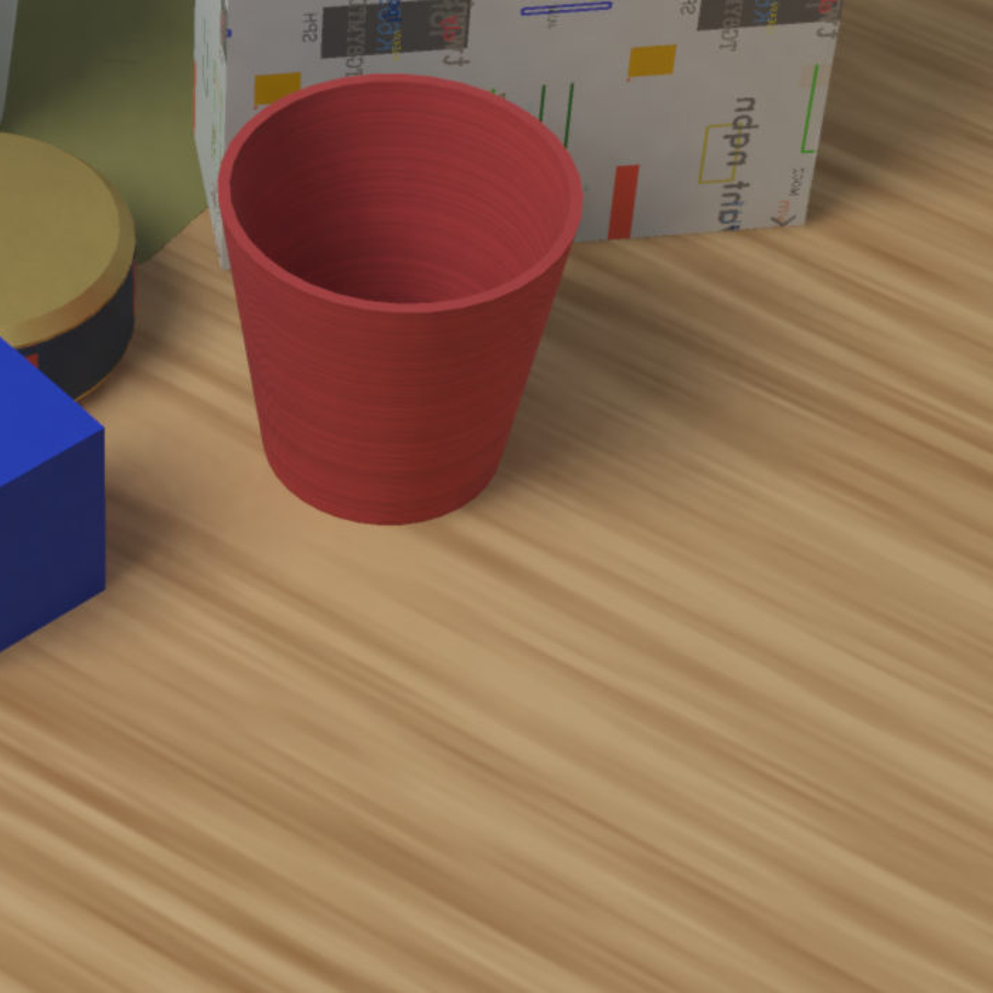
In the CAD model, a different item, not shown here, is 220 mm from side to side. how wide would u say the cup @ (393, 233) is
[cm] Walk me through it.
Distance ≈ 85.8 cm
Opposite edges: (225, 242), (537, 345)
Apparent size = √((537 − 225)² + (345 − 242)²) = 329 px
Focal length ≈ 3610 px
True size = distance × apparent size / focal length = 85.8 × 329 / 3610 = 7.8 cm
